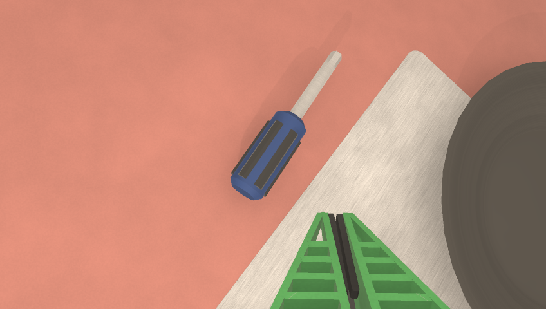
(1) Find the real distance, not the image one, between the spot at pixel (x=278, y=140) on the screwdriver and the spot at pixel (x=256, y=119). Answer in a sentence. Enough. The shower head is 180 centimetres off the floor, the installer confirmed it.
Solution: Measured point to point, the spot at pixel (x=278, y=140) on the screwdriver and the spot at pixel (x=256, y=119) are 2.9 centimetres apart.
